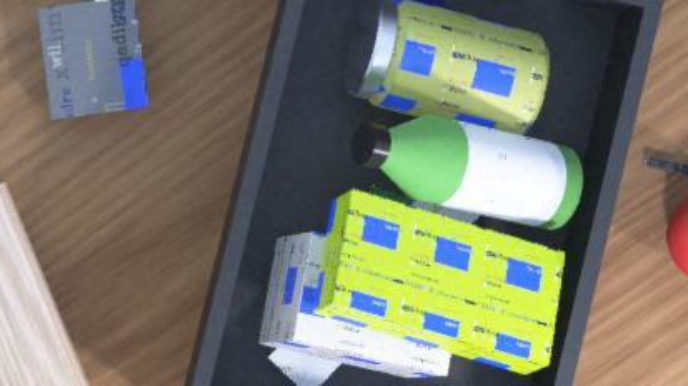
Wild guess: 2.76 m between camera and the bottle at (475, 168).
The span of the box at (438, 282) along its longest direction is 0.17 m.
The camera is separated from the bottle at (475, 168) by 2.41 m.
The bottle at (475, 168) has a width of 0.06 m.
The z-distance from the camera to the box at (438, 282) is 2.4 m.
